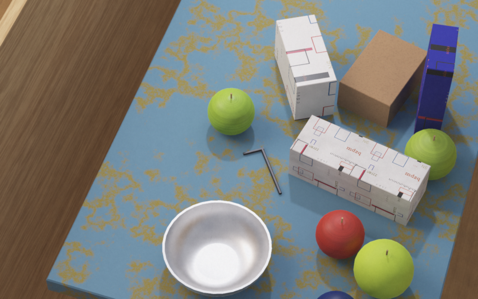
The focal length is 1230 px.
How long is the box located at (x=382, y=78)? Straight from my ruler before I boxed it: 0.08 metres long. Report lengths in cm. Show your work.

True span ≈ 8.0 cm (from the question)
So the length is 8.0 cm.
